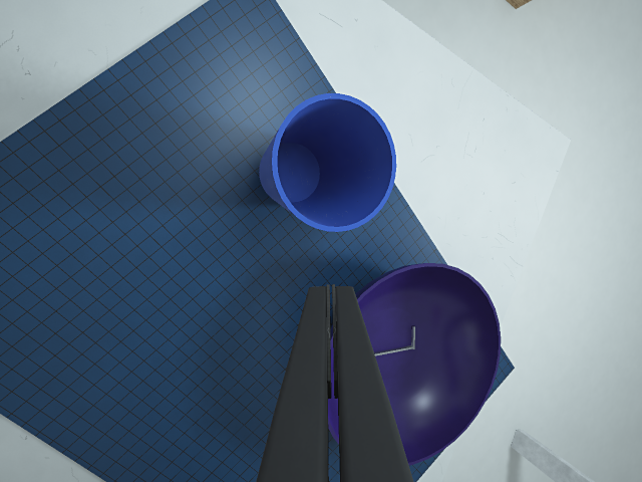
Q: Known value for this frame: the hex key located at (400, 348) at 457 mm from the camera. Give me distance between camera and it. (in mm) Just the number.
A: 457
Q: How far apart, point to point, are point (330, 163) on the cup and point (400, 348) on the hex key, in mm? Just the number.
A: 262
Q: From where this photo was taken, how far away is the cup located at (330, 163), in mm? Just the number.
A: 363
